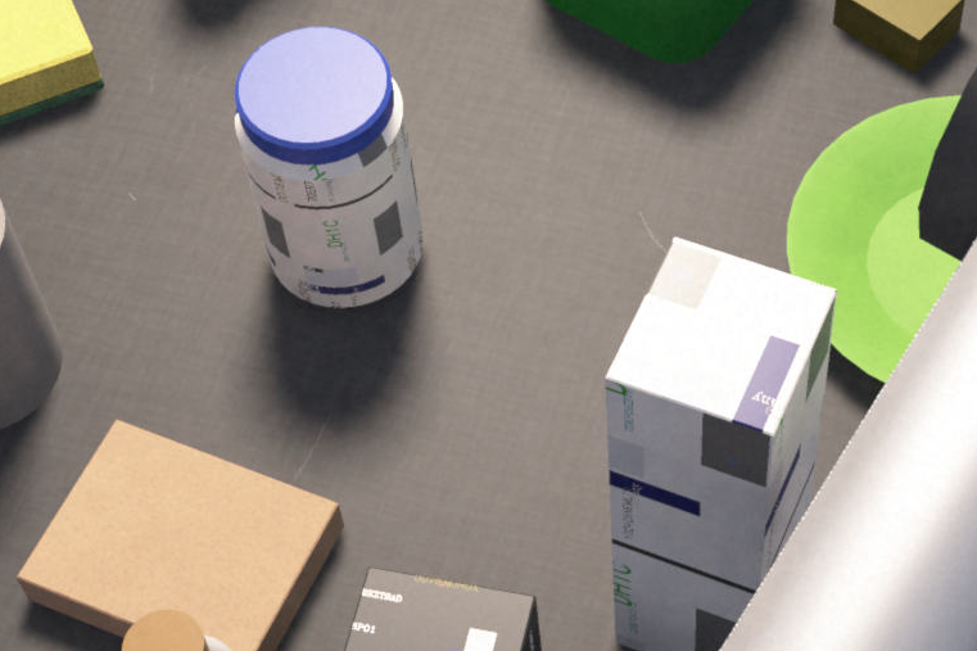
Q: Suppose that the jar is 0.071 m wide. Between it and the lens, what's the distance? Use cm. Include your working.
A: Real span = 7.1 cm (as stated)
Edges: (251, 186), (409, 147)
Span in the image = √((409 - 251)² + (186 - 147)²) = 163 px
Focal length ≈ 2170 px
Distance = focal length × real span / span in the image = 2170 × 7.1 / 163 = 94.5 cm
